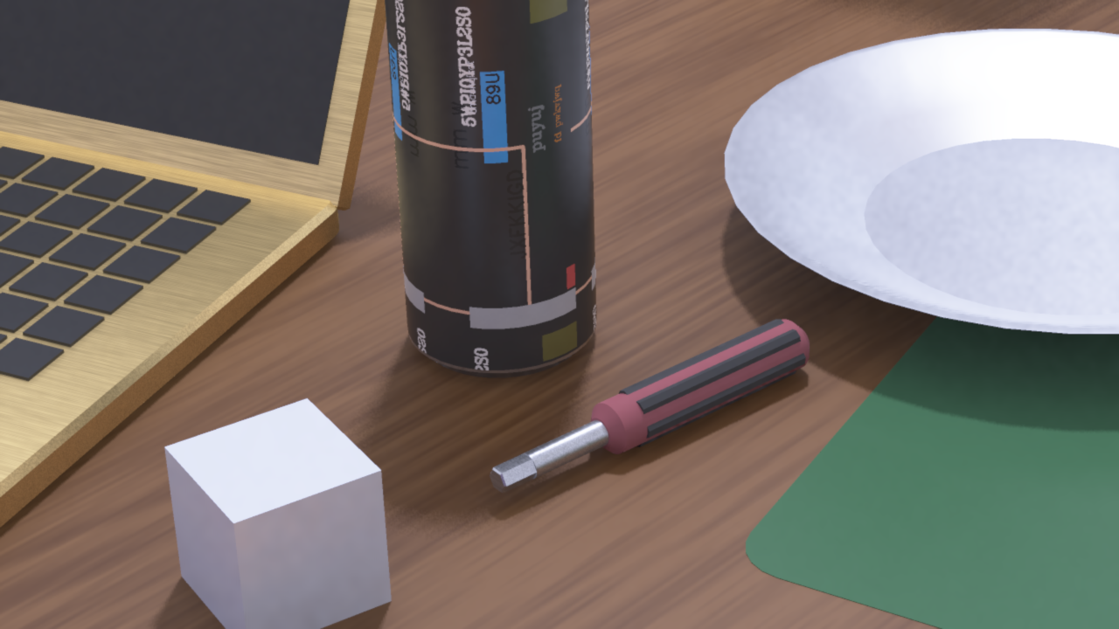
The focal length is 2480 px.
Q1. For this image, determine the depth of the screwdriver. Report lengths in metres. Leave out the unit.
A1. 0.64

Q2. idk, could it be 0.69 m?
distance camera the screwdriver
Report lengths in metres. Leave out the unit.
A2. 0.64

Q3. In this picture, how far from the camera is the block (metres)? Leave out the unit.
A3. 0.57

